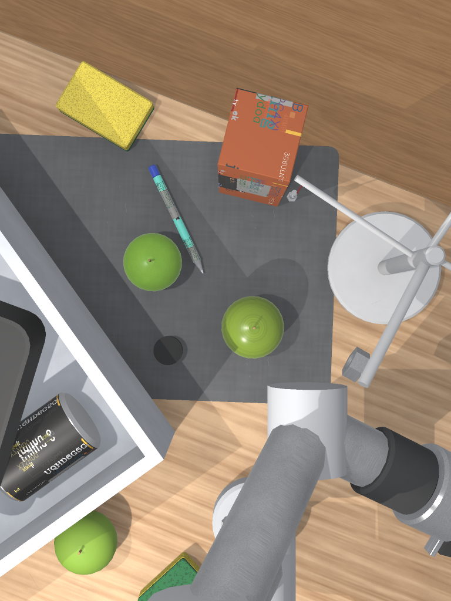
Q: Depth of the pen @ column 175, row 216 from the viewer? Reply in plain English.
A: About 914 millimetres.
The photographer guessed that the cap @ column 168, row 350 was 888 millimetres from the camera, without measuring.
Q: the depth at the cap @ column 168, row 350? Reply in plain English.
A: The camera is 909 millimetres from the cap @ column 168, row 350.
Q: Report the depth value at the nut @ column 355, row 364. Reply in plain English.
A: Roughly 700 millimetres.
